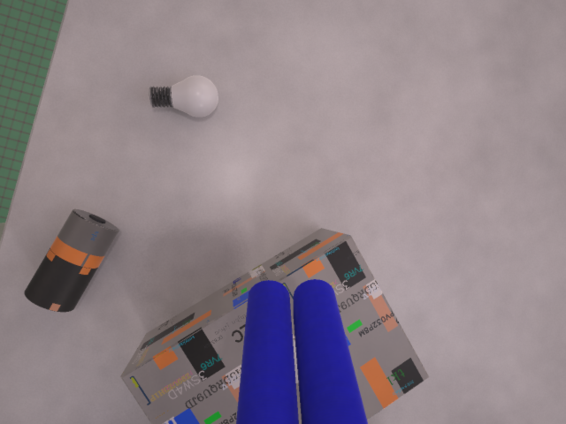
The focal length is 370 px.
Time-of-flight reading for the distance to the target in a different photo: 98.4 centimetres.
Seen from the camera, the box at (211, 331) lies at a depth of 17.3 centimetres.
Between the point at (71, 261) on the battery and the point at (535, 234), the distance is 29.9 centimetres.
